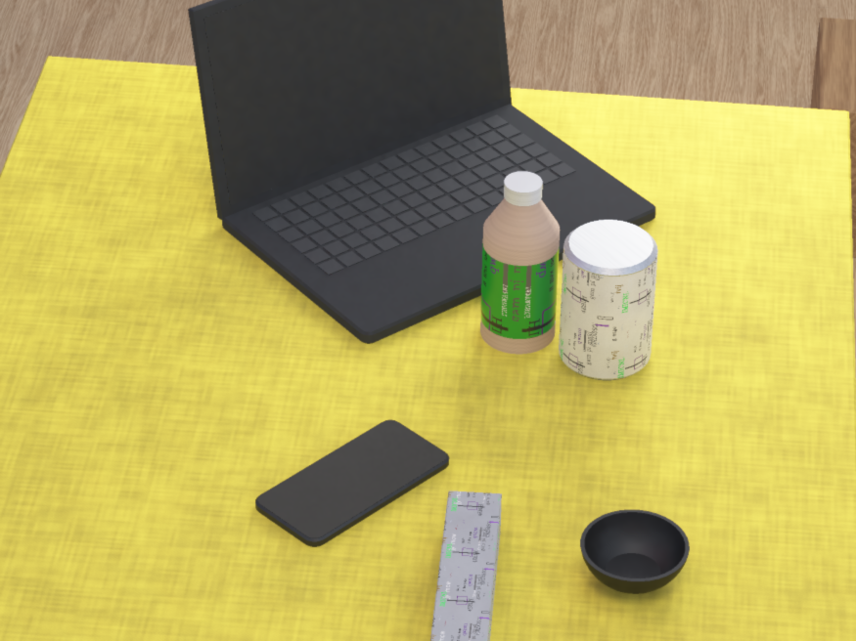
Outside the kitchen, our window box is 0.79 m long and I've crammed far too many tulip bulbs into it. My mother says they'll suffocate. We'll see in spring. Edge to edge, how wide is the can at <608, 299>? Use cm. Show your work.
Depth ≈ 235.5 cm
Edge pixels: (562, 297), (653, 302)
Size in pixels = √((653 - 562)² + (302 - 297)²) = 91 px
Focal length ≈ 3000 px
Actual size = depth · size in pixels / focal length = 235.5 · 91 / 3000 = 7.1 cm
